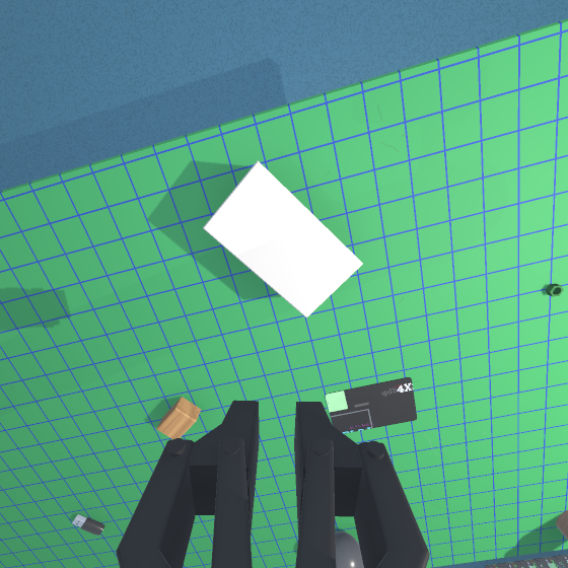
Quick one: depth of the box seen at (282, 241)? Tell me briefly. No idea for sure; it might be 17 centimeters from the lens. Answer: About 18.1 centimeters.
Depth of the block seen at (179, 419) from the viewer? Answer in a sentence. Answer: I'd say 26.7 centimeters.
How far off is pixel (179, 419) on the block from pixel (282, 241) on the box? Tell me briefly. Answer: 20.7 centimeters
